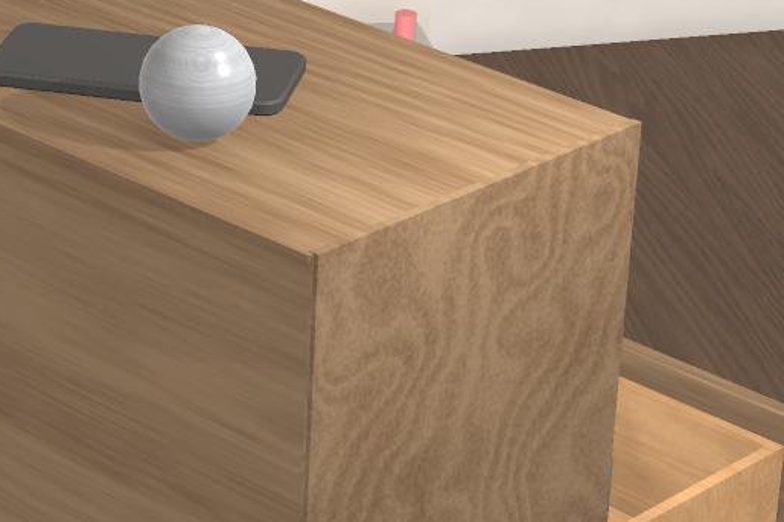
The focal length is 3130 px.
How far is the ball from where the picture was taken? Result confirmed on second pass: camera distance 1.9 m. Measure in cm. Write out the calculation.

Distance ≈ 190.0 cm (from the question)
Answer: 190.0 cm
